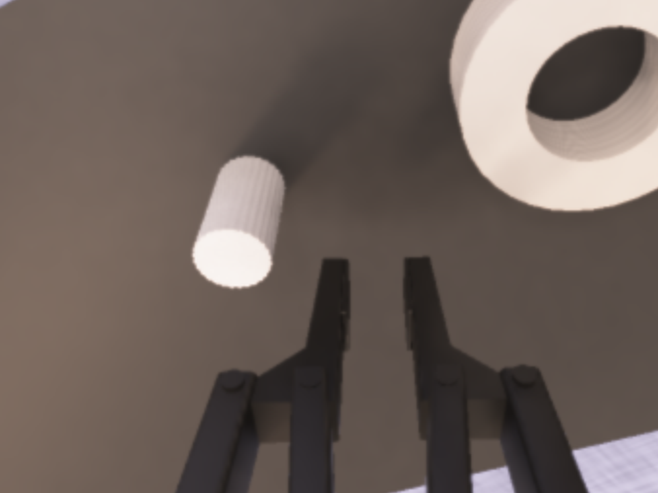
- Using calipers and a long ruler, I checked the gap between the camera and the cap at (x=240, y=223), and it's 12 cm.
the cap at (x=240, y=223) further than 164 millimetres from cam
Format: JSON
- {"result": false}
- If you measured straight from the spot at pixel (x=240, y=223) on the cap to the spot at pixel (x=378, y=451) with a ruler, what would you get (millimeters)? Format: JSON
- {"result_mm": 125}
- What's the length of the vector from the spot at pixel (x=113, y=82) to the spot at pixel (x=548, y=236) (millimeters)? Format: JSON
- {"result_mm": 106}
